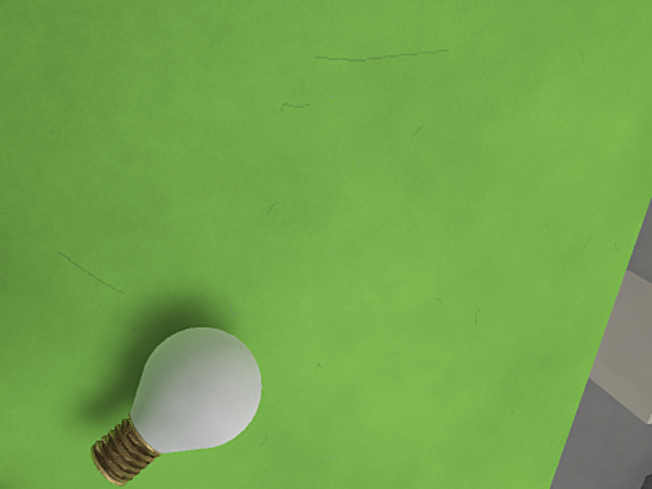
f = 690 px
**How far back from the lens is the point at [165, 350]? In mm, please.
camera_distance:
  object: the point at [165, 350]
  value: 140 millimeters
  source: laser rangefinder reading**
140

